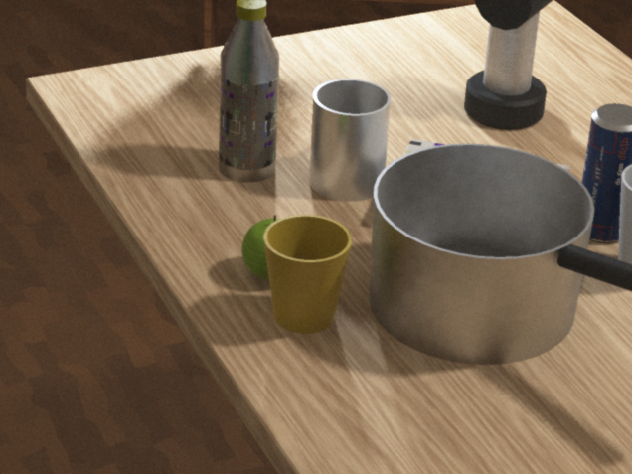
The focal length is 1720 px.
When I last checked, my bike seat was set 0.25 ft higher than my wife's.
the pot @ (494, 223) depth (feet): 5
